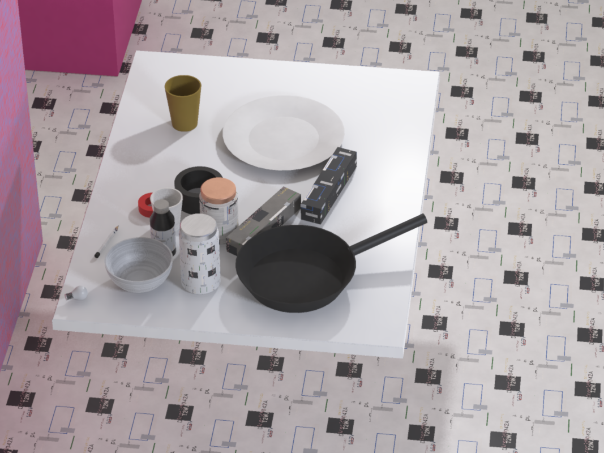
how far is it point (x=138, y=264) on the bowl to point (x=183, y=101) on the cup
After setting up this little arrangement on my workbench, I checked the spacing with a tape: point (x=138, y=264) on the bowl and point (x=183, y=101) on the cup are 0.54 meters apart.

0.54 meters

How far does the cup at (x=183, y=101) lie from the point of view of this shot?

approx. 5.79 meters

